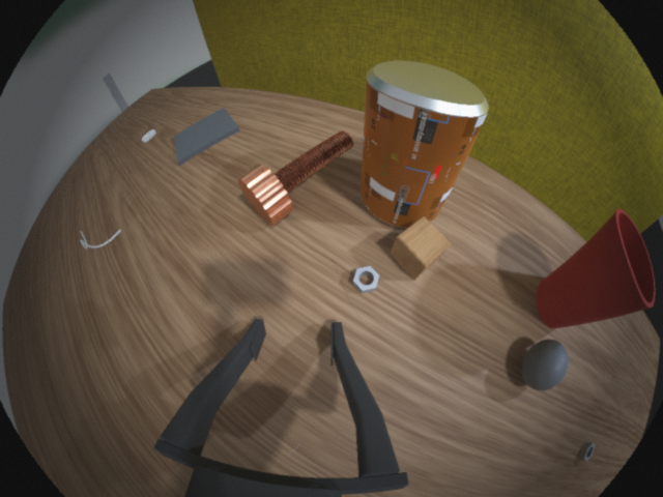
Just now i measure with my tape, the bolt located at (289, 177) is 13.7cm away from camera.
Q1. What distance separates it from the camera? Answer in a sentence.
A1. You said it's 13.7cm.

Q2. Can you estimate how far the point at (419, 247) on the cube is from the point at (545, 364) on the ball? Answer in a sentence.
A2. I get 10.2cm.

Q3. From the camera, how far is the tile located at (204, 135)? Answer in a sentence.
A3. The camera is 20.7cm from the tile located at (204, 135).

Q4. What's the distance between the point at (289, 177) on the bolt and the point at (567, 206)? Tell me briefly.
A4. Straight line: 55.1cm.

